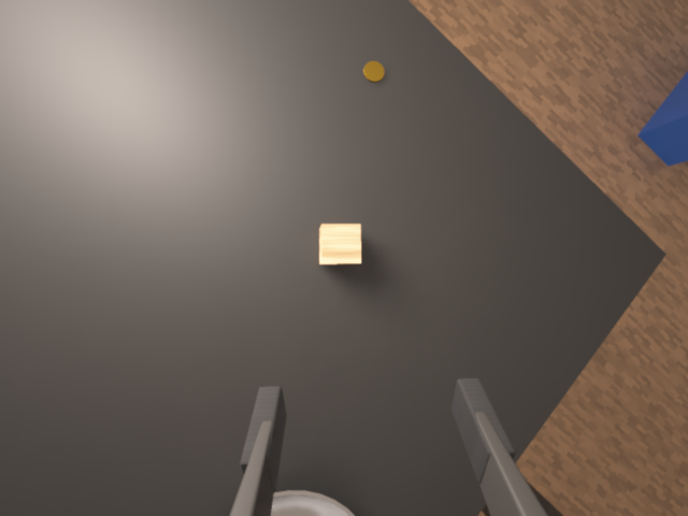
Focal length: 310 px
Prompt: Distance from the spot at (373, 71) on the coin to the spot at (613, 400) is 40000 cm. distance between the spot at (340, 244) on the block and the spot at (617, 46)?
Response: About 163.6 cm.

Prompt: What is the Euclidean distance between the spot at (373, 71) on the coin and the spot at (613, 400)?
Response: Roughly 146.1 cm. The 40000 cm figure must have the wrong number or unit.

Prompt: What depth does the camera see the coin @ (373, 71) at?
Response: About 27.4 cm.

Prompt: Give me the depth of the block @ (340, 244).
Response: About 23.7 cm.

